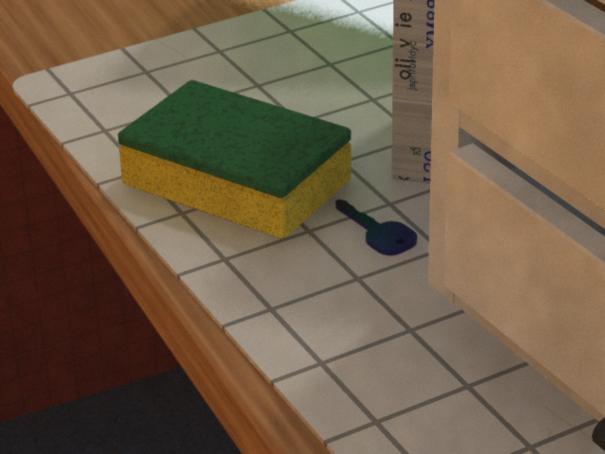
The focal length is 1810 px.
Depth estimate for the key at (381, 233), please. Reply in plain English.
The camera sees the key at (381, 233) at a depth of 76 cm.
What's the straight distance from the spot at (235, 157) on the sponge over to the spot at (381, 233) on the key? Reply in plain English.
As the crow flies, the spot at (235, 157) on the sponge to the spot at (381, 233) on the key is 7 cm.
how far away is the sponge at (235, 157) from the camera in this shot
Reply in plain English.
Relative to the camera, the sponge at (235, 157) sits at a depth of 77 cm.
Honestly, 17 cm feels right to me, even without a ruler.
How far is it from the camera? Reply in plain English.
The camera is separated from the sponge at (235, 157) by 77 cm.
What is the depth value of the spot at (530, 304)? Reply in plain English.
The spot at (530, 304) has a depth from the camera of 65 cm.
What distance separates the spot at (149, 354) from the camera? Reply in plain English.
Relative to the camera, the spot at (149, 354) sits at a depth of 202 cm.
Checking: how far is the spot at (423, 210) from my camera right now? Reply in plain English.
The distance from the camera to the spot at (423, 210) is 78 cm.
